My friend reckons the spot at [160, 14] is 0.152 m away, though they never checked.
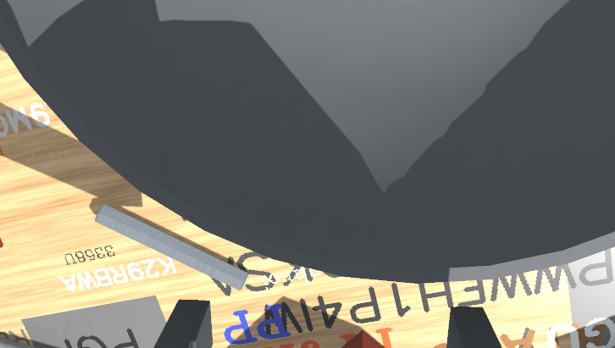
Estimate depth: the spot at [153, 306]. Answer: 0.179 m
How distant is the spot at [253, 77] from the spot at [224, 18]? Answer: 0.015 m
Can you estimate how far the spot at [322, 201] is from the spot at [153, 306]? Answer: 0.085 m
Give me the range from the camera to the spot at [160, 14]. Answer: 0.124 m
